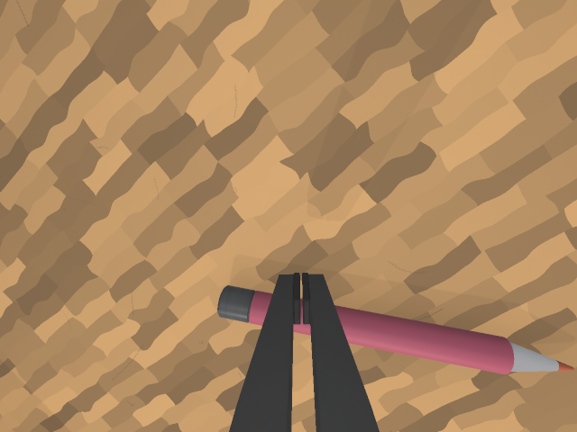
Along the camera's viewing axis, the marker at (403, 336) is 12 centimeters out.
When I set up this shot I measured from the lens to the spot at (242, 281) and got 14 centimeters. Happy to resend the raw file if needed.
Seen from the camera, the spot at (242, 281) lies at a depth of 14 centimeters.
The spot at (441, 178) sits 12 centimeters from the camera.
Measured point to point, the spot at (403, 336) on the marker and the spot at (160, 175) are 12 centimeters apart.
